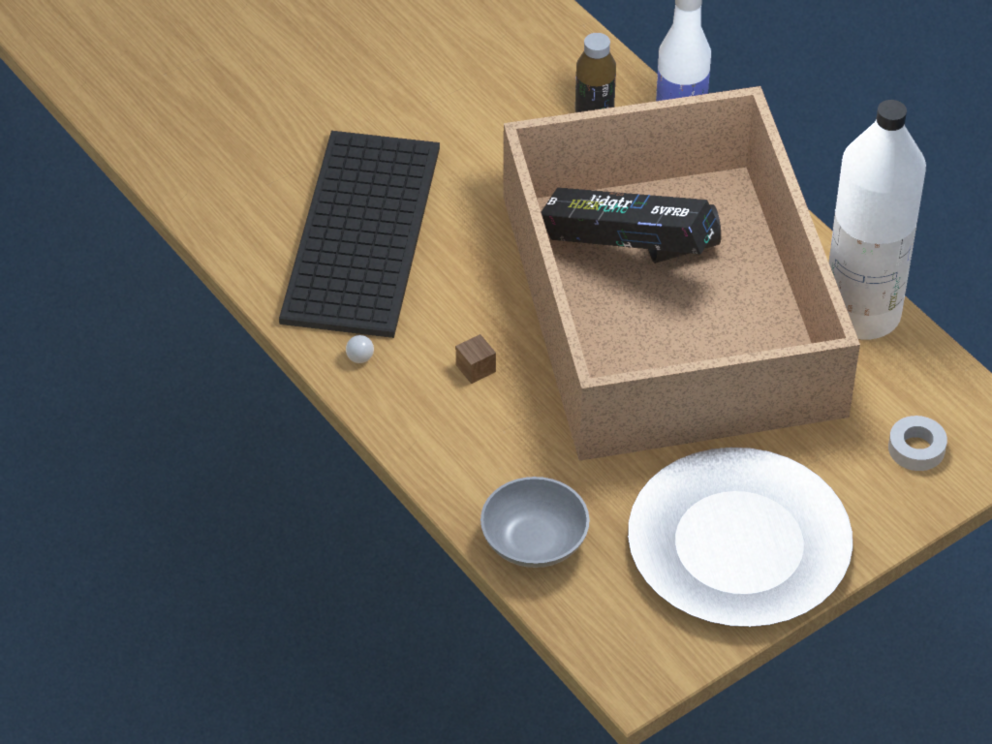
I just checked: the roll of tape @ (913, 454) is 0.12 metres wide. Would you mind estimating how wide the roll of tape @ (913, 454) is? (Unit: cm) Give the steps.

Real size = 12.0 cm (your figure)
So the width is 12.0 cm.
